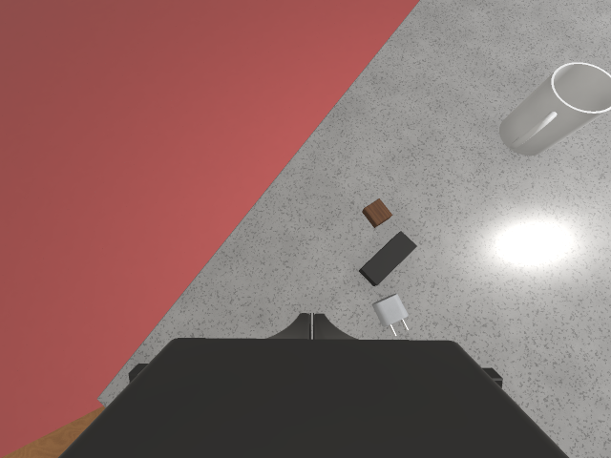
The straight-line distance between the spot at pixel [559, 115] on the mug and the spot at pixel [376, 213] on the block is 28.4 centimeters.
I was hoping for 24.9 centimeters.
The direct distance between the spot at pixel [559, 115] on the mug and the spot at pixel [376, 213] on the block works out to 28.4 centimeters.
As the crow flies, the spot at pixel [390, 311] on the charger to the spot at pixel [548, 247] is 27.5 centimeters.
